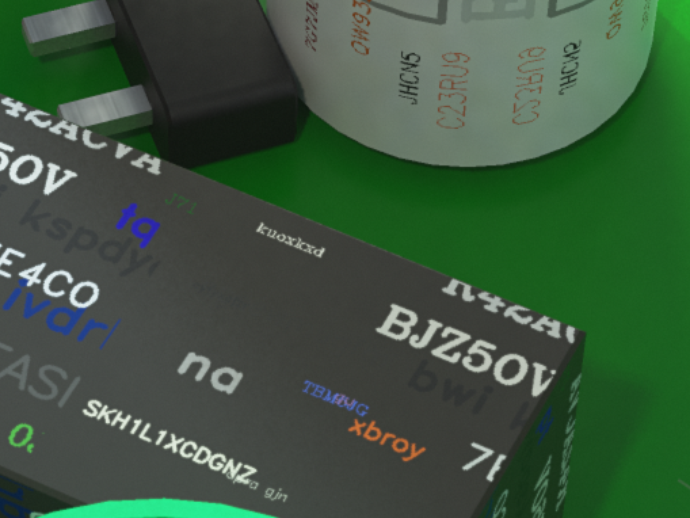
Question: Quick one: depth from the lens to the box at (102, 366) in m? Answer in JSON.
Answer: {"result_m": 0.571}

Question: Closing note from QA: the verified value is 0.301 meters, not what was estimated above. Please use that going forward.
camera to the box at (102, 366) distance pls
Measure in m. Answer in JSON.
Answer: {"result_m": 0.301}

